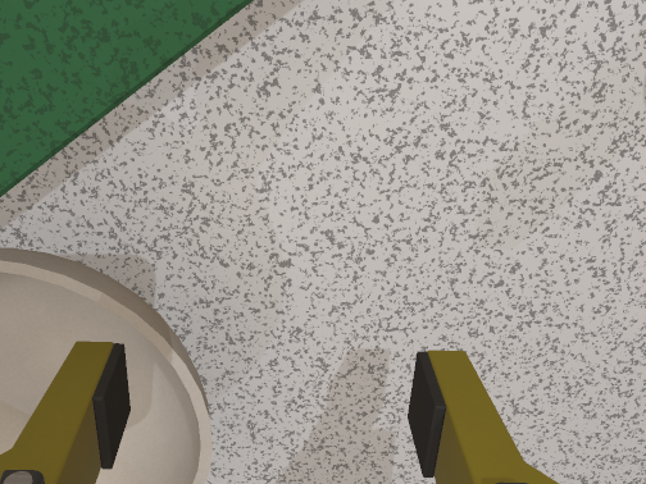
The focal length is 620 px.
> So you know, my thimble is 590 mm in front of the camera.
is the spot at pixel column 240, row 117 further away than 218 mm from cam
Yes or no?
no
